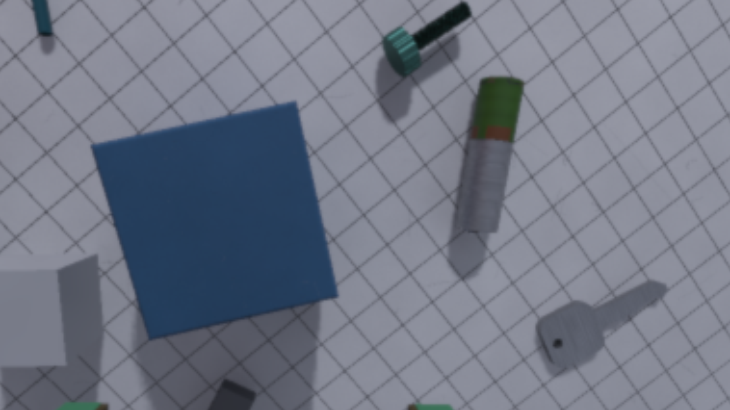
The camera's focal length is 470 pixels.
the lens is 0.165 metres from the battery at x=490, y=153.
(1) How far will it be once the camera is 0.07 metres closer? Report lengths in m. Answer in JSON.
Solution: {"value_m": 0.095}
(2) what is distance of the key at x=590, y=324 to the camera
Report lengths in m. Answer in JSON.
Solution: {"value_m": 0.187}
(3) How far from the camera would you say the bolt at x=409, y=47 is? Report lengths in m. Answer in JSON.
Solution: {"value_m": 0.158}
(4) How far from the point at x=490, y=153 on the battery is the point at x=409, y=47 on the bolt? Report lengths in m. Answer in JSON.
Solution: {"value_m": 0.044}
